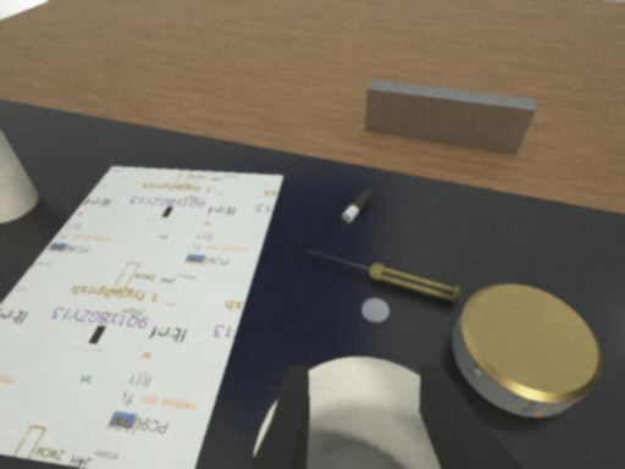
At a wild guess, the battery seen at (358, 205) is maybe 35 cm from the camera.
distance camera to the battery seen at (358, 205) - 37 cm
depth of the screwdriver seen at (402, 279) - 31 cm
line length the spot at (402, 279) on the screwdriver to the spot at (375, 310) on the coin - 3 cm
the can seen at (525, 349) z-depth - 24 cm
